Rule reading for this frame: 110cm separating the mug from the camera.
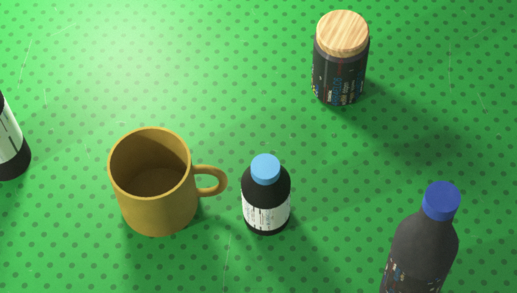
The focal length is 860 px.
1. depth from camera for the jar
105.7cm
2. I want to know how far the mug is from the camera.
110cm
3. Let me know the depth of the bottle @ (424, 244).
84.8cm
